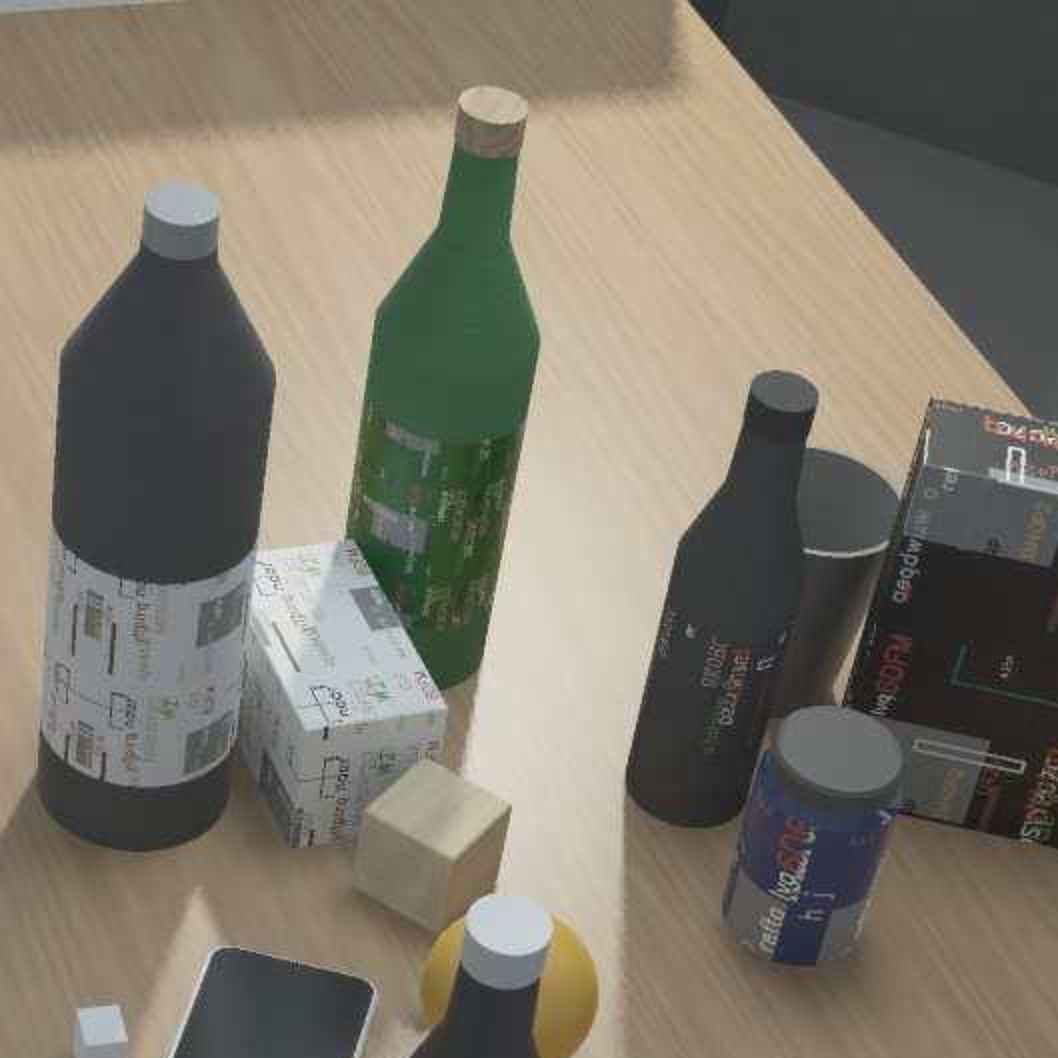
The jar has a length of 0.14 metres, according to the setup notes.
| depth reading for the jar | 1.57 metres |
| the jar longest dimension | 0.14 metres |
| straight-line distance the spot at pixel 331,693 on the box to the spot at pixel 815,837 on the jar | 0.26 metres |
